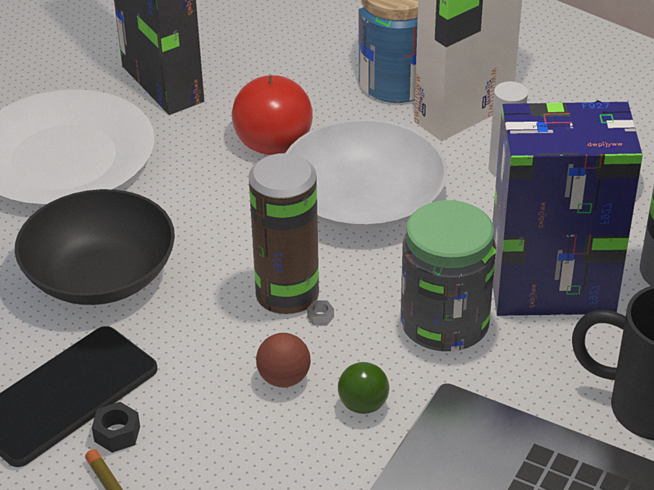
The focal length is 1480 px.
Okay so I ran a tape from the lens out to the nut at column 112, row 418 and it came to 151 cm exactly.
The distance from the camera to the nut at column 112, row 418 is 151 cm.
